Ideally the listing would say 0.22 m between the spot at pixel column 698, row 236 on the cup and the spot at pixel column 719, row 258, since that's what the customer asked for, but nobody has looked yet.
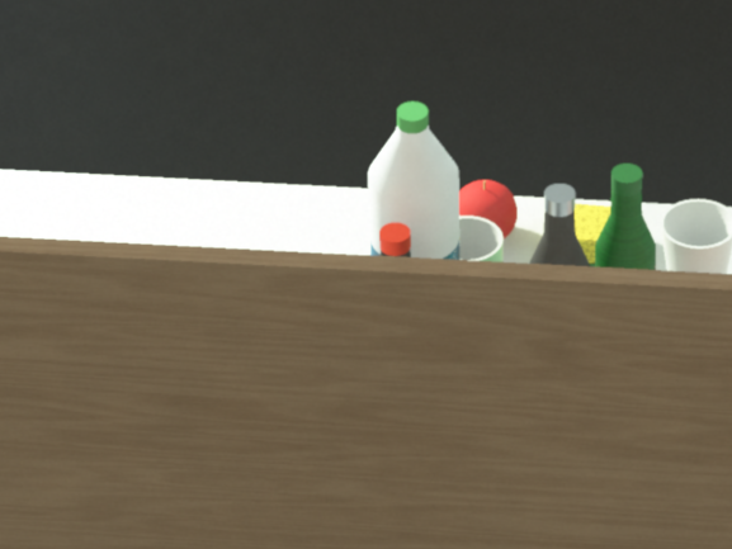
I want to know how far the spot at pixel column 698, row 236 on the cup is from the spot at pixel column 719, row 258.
0.07 m
